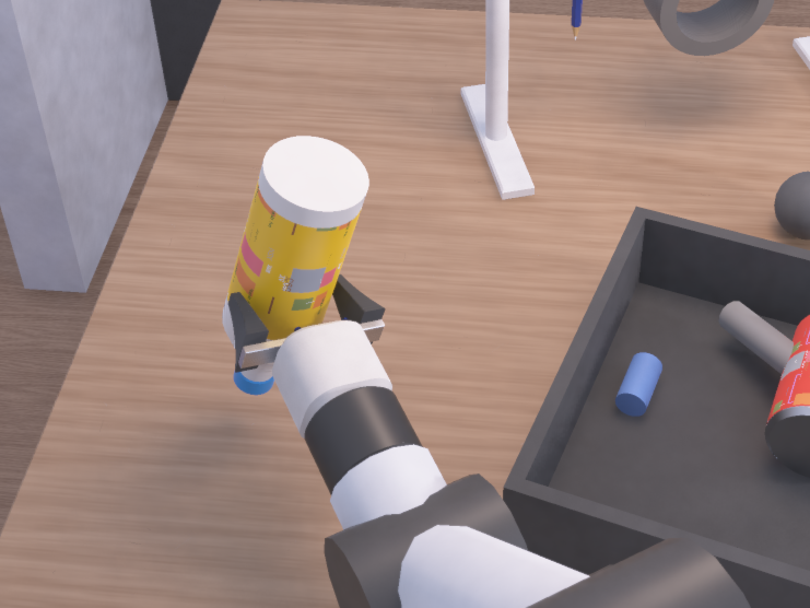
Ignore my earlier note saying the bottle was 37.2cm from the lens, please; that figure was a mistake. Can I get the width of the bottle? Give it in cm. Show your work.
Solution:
Distance from the camera ≈ 91.5 cm
Endpoints: (244, 233), (342, 260)
Span in the image = sqrt((342 - 244)^2 + (260 - 233)^2) = 102 px
Focal length ≈ 1400 px
True span = distance from the camera * span in the image / focal length = 91.5 * 102 / 1400 = 6.7 cm
